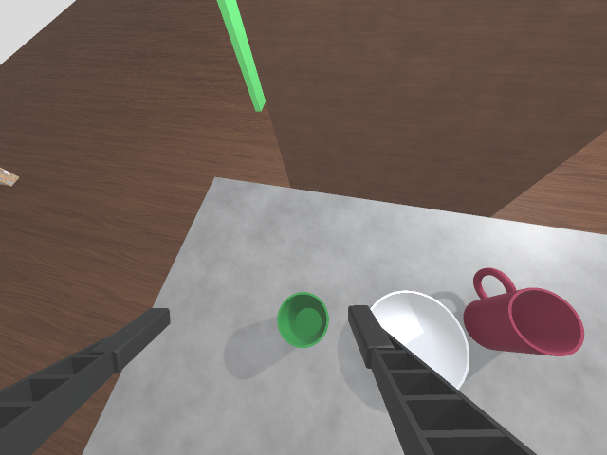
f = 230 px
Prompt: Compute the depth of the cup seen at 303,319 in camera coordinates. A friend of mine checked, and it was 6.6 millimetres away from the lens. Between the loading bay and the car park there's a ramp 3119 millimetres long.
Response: 6.6 millimetres can't be right. It looks like about 374 millimetres.

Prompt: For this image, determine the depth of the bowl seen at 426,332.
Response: 346 millimetres

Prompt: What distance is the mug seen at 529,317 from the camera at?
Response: 310 millimetres

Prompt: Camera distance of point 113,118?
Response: 2042 millimetres

